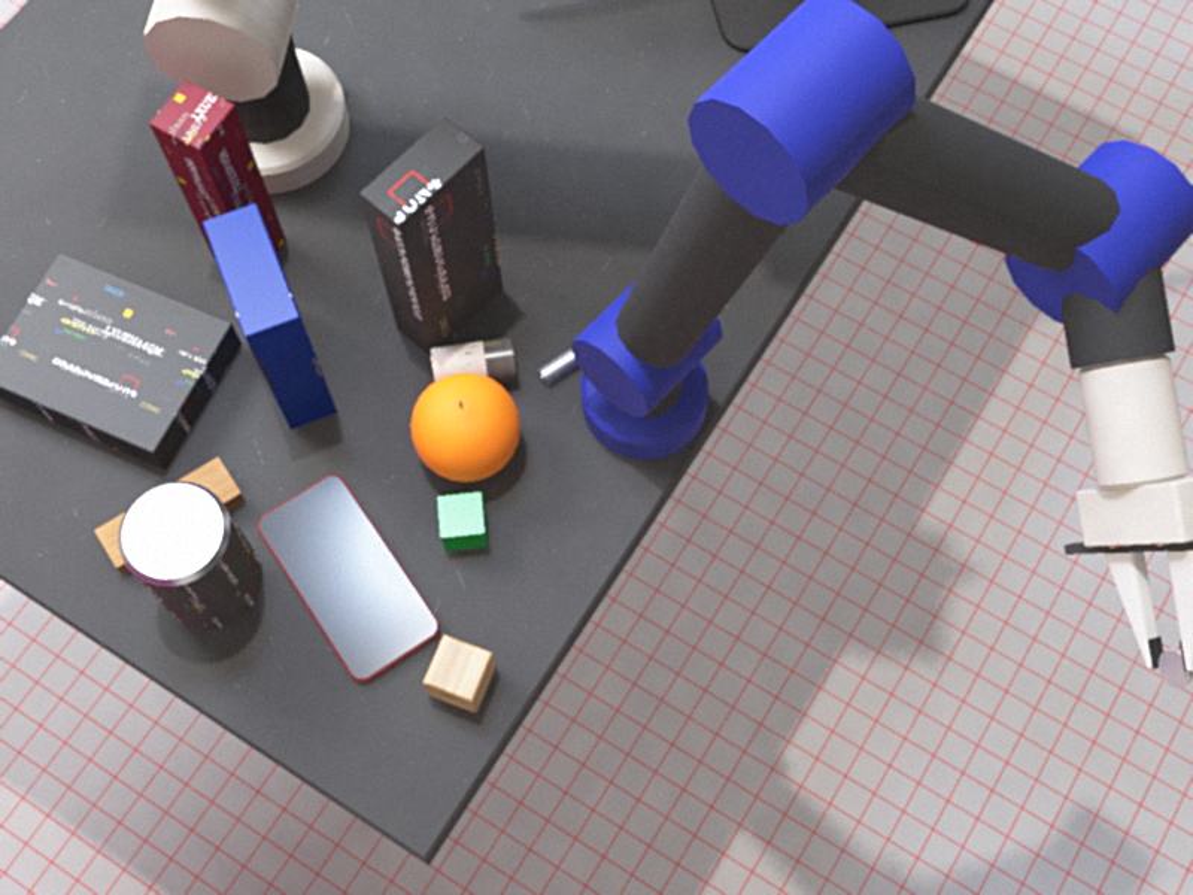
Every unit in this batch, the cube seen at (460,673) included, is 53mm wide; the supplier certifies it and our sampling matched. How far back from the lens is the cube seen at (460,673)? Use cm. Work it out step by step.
Physical span ≈ 5.3 cm (given)
Edge pixels: (433, 662), (487, 684)
Apparent span = √((487 − 433)² + (684 − 662)²) = 58 px
Focal length ≈ 1500 px
Distance = focal length × physical span ÷ apparent span = 1500 × 5.3 ÷ 58 = 137.1 cm
